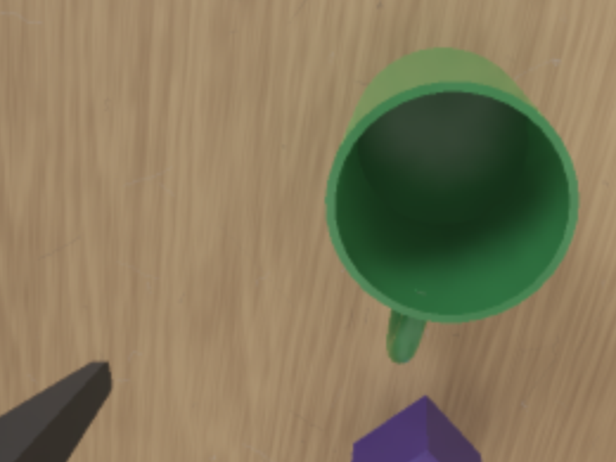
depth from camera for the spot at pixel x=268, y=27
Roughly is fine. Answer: 30 cm.
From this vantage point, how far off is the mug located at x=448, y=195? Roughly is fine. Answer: 31 cm.
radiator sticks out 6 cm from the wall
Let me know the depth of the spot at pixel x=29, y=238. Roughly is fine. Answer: 35 cm.
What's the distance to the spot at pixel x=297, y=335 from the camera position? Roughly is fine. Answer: 35 cm.
